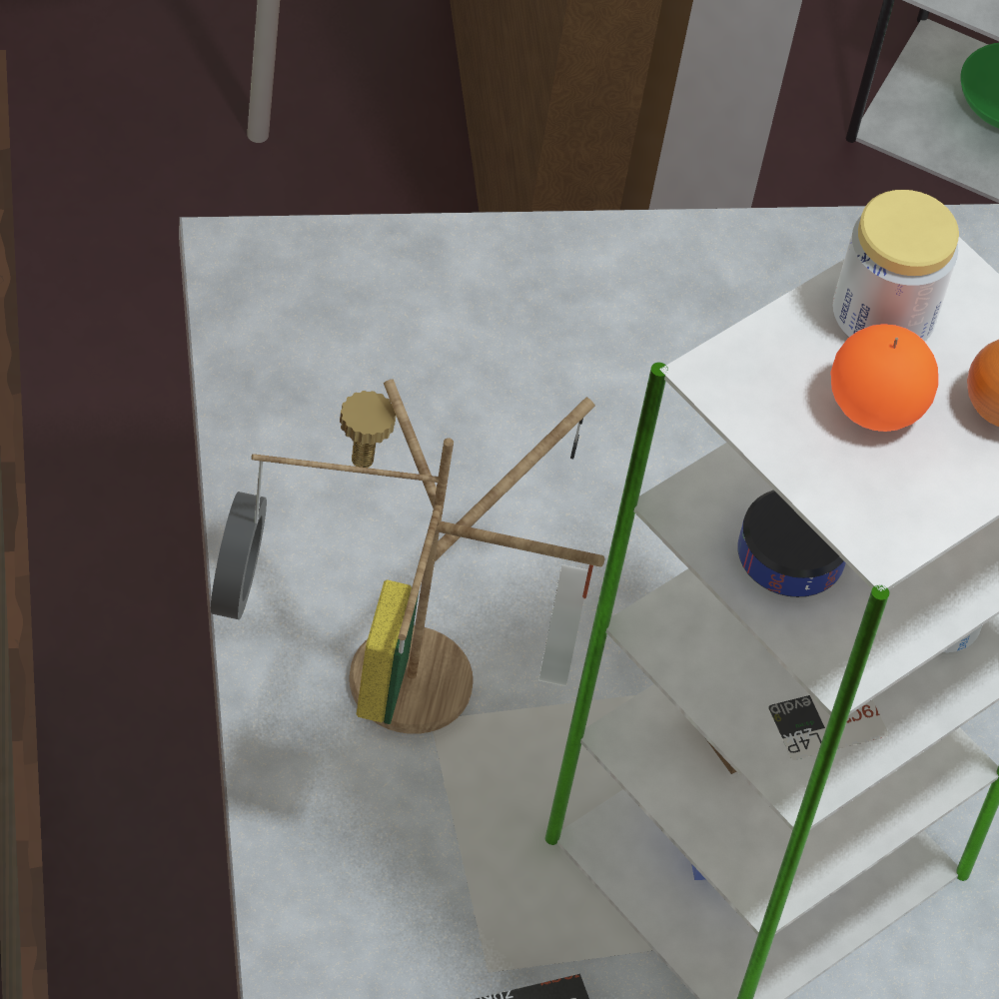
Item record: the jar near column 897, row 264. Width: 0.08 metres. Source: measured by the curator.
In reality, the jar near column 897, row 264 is 0.08 metres wide.
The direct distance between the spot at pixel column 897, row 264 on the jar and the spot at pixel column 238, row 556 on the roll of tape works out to 0.73 metres.
